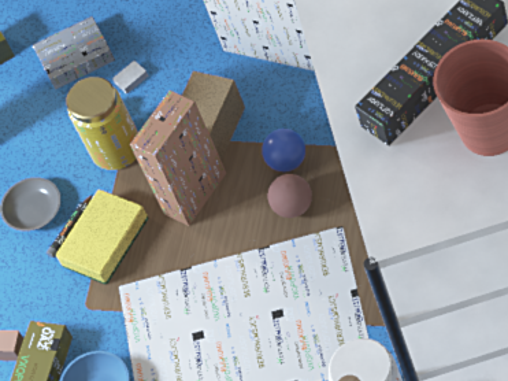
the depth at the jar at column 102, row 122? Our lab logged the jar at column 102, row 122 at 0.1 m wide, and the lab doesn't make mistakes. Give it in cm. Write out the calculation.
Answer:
Real size ≈ 10.0 cm (from the question)
Edges: (79, 135), (127, 111)
Size in the image = sqrt((127 - 79)^2 + (135 - 111)^2) = 54 px
Focal length ≈ 2290 px
Distance = focal length * real size / size in the image = 2290 * 10.0 / 54 = 424.1 cm
